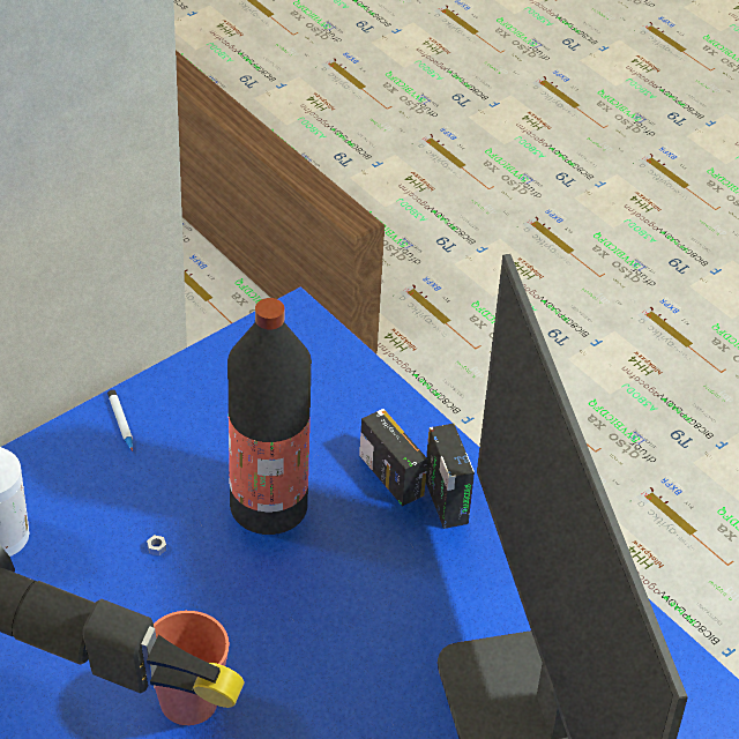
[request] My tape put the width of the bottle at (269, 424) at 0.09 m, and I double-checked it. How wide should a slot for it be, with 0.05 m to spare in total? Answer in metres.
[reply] 0.14 m
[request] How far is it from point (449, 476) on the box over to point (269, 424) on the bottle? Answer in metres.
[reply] Approx. 0.23 m
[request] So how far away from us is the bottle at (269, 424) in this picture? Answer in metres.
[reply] Approx. 2.2 m
